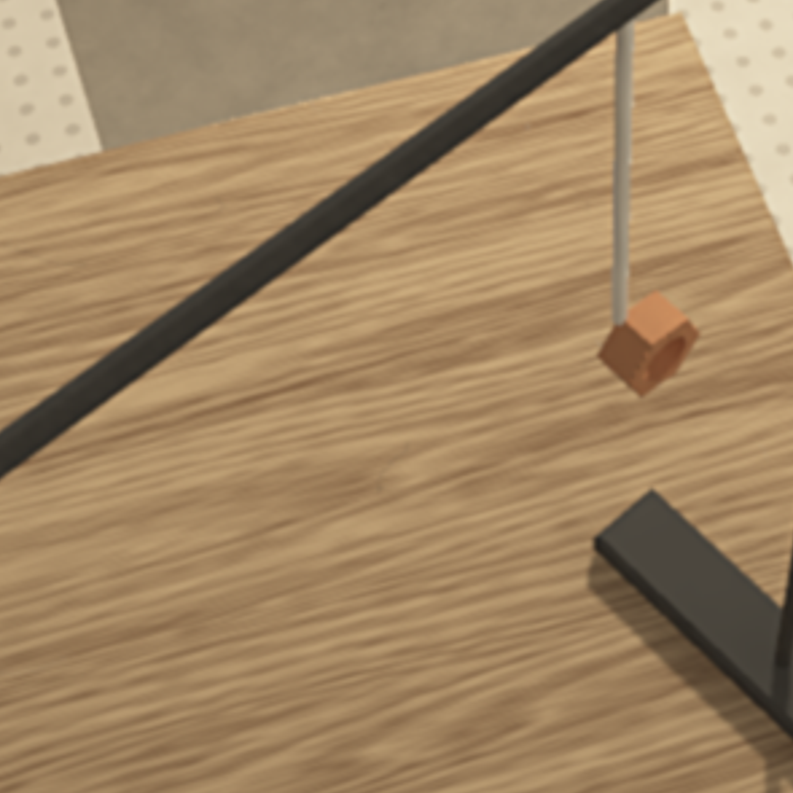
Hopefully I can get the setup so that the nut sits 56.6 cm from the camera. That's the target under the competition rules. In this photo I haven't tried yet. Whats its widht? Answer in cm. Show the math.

Depth ≈ 45.9 cm
Opposite edges: (617, 375), (680, 312)
Span in the image = √((680 - 617)² + (375 - 312)²) = 89 px
Focal length ≈ 2150 px
True span = depth × span in the image / focal length = 45.9 × 89 / 2150 = 1.9 cm
